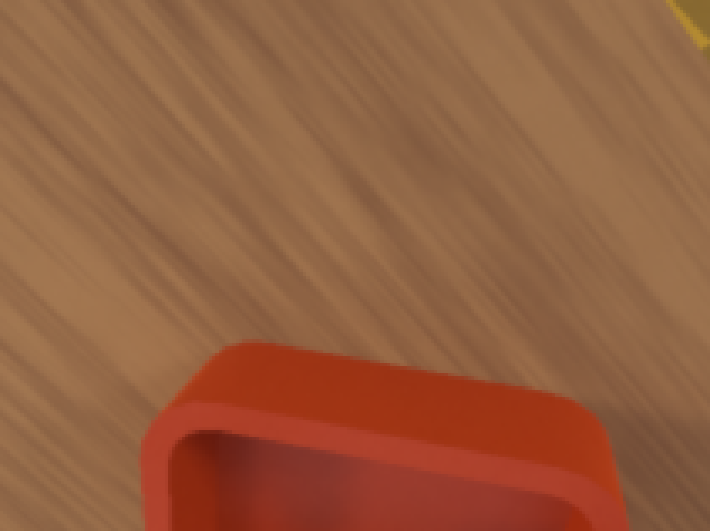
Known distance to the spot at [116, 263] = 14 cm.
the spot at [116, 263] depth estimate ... 14 cm.
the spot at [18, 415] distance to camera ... 15.8 cm.
